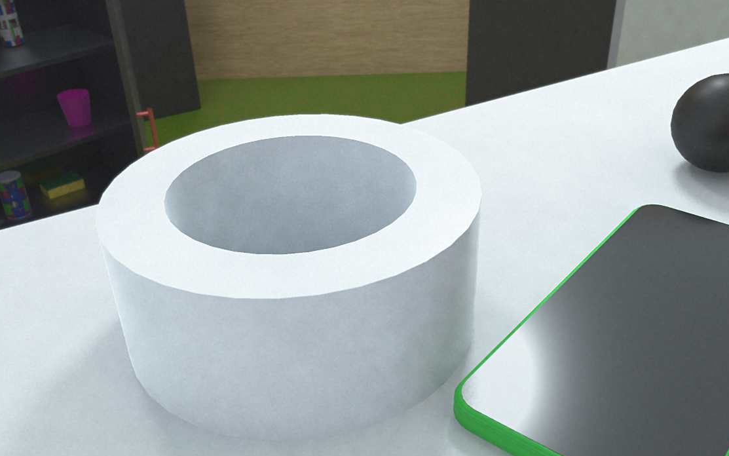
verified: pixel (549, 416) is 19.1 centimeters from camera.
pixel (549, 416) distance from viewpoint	19.1 centimeters.
